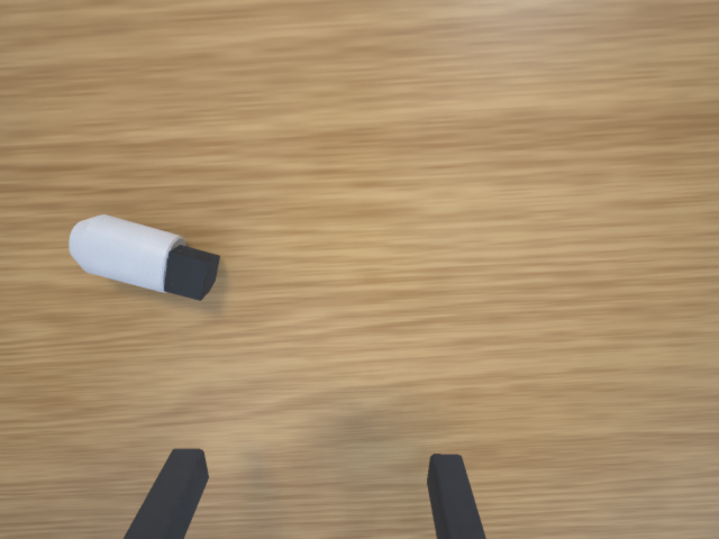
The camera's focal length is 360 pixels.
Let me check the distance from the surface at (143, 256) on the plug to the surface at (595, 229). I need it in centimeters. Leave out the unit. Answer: 16.4
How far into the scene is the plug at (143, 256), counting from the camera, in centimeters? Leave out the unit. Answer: 12.3
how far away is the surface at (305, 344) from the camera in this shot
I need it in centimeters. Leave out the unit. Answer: 15.6
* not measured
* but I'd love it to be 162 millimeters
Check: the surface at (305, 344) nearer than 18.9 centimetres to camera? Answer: yes
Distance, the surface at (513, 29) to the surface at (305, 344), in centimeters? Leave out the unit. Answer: 13.6
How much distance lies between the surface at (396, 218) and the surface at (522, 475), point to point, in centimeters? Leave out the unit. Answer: 14.9
